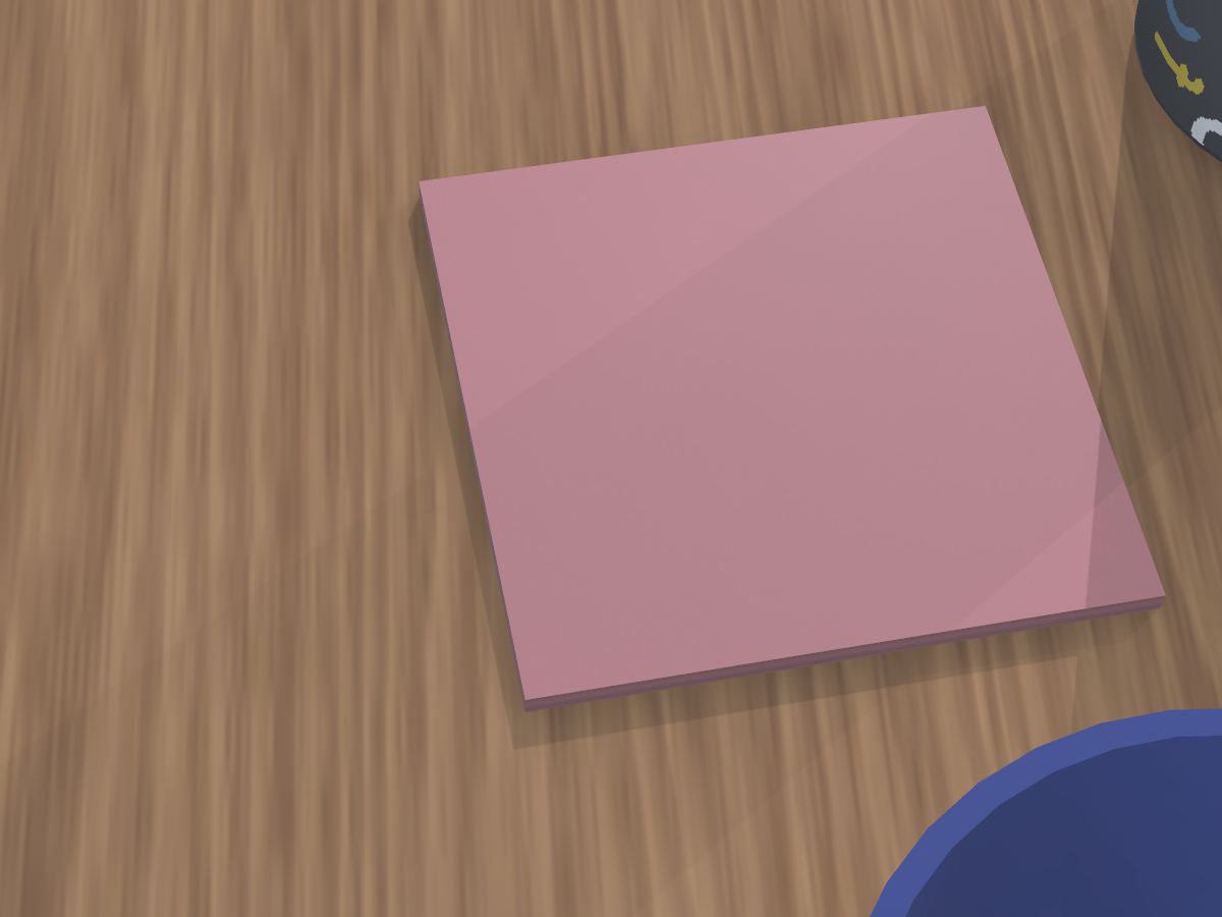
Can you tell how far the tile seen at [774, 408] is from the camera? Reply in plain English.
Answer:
It's roughly 14.9 inches from the lens.
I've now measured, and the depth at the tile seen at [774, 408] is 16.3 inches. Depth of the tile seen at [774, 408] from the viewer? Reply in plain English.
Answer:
The camera is 16.3 inches from the tile seen at [774, 408].
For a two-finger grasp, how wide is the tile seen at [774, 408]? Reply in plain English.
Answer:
4.1 inches
